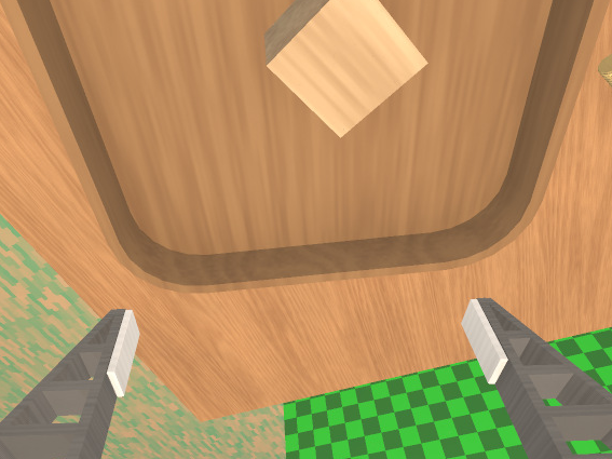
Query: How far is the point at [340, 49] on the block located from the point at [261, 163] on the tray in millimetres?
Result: Around 76 mm.
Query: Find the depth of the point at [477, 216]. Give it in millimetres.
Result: Depth: 229 mm.
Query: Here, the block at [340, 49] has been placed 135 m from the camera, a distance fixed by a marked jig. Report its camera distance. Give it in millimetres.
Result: About 135 mm, going by the photo. Is 135 m a typo?
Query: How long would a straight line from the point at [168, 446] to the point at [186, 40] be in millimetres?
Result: About 2466 mm apart.
